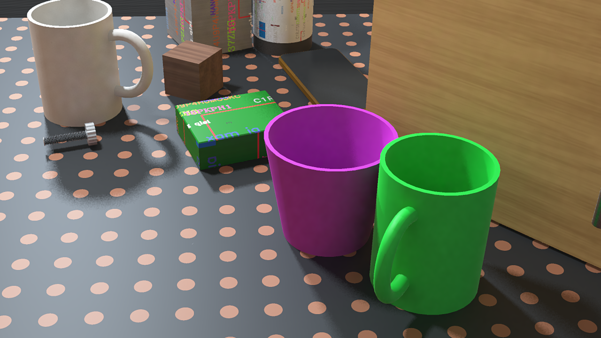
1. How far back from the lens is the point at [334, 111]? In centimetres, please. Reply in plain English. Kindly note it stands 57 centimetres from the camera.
The point at [334, 111] is at a depth of 57 centimetres.
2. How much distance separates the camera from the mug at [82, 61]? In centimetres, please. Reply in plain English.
The camera sees the mug at [82, 61] at a depth of 66.5 centimetres.
